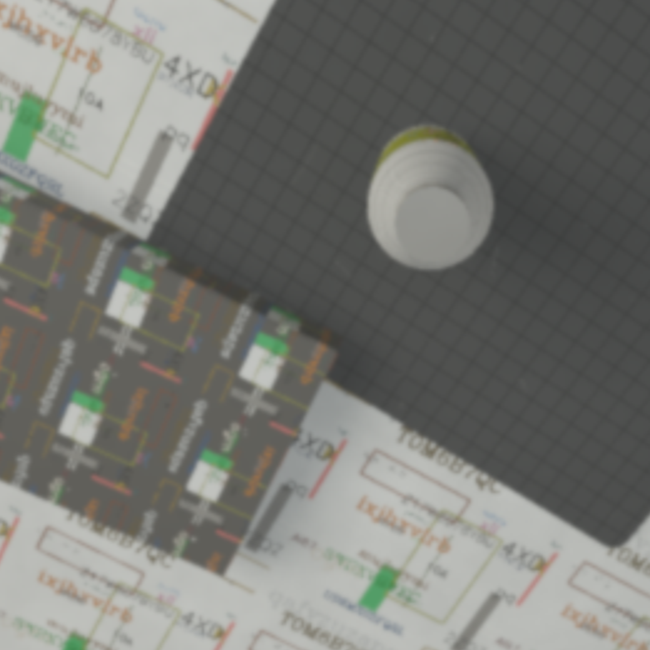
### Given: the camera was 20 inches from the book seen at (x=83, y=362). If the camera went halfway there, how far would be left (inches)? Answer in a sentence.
That would be 10 inches.

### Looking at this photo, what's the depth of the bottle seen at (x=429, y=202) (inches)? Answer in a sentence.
That's 14 inches.

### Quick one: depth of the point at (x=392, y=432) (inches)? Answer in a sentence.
The depth is 21.1 inches.

